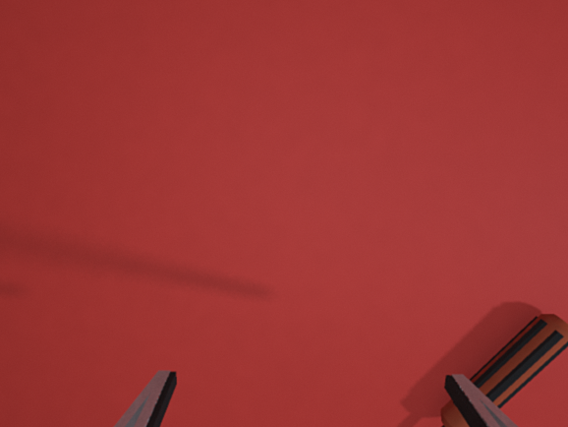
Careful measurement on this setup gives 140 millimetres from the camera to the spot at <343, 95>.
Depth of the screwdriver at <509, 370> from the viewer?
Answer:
152 millimetres.
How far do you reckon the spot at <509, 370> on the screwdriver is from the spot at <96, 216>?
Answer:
172 millimetres.
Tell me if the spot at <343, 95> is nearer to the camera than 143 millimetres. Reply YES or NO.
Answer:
YES.
